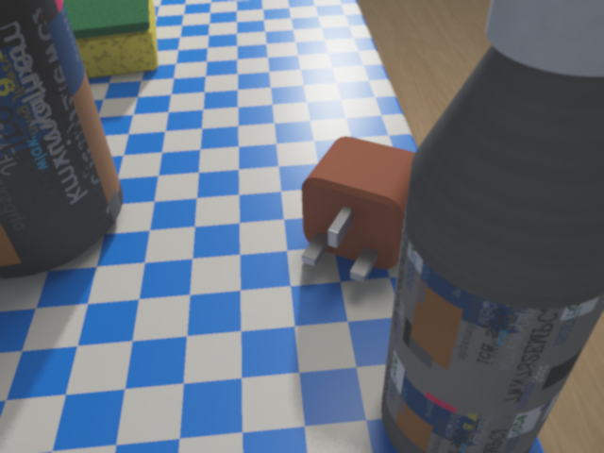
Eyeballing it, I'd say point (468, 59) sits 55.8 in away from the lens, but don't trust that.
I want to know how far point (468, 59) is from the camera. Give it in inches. 88.8
